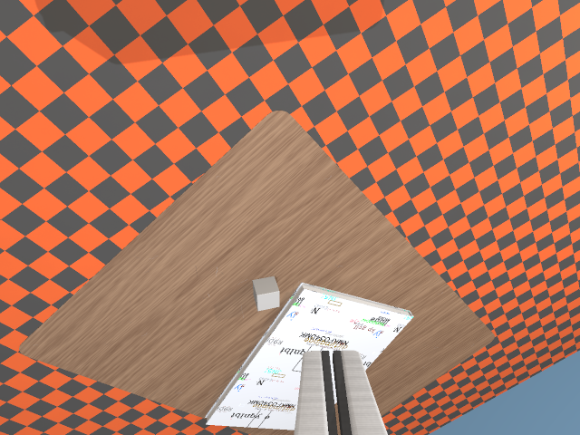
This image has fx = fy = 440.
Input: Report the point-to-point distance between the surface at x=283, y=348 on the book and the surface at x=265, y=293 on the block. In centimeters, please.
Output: 9.6 centimetres
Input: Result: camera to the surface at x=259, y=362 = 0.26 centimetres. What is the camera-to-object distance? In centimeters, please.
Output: That 0.26 centimetres doesn't fit this picture. I'd estimate 44.8 centimetres.
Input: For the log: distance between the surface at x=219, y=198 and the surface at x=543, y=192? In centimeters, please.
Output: 31.4 centimetres
